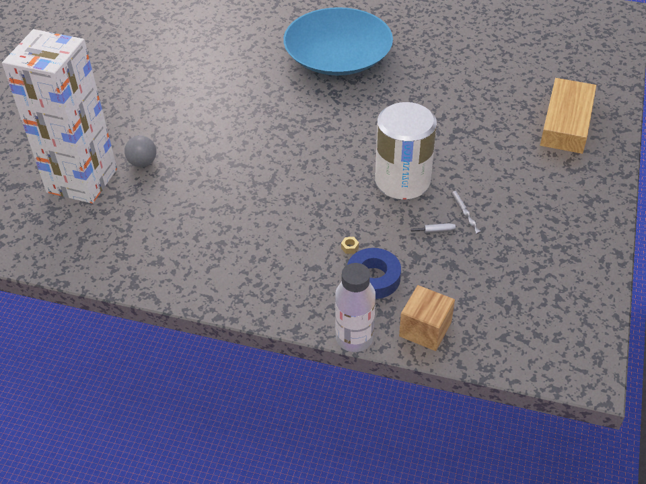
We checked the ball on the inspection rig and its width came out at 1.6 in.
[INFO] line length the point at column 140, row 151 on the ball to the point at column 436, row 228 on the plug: 15.6 in
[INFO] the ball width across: 1.6 in
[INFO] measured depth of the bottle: 36.5 in
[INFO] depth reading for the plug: 43.1 in
